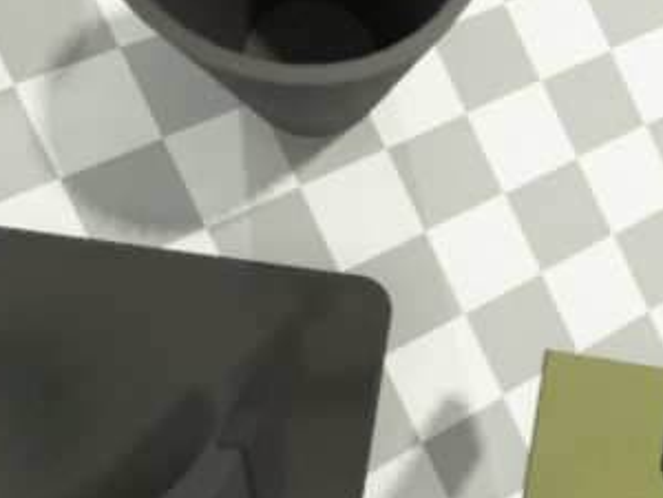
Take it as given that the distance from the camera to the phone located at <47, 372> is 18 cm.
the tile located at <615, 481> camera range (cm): 19
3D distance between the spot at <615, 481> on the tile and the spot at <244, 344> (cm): 12
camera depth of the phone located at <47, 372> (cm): 18
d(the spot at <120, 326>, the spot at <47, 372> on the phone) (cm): 2
